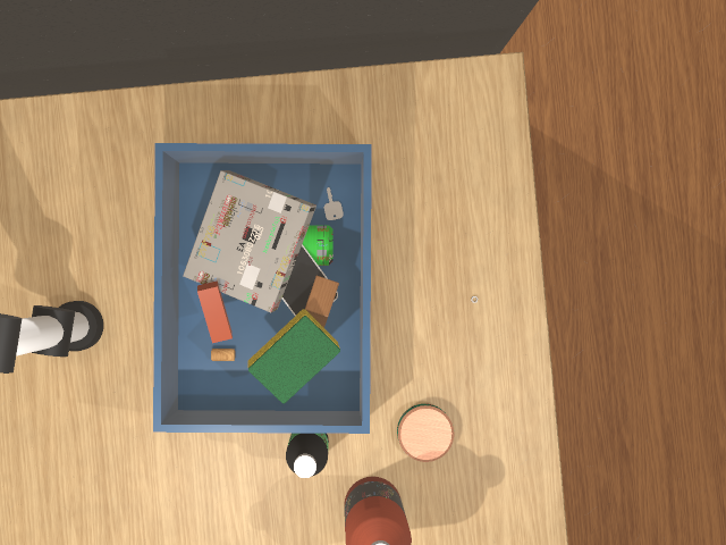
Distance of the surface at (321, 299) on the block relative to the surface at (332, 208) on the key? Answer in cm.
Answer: 19
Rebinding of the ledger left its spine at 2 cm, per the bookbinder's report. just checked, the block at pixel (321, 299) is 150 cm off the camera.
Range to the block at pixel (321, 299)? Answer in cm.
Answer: 150
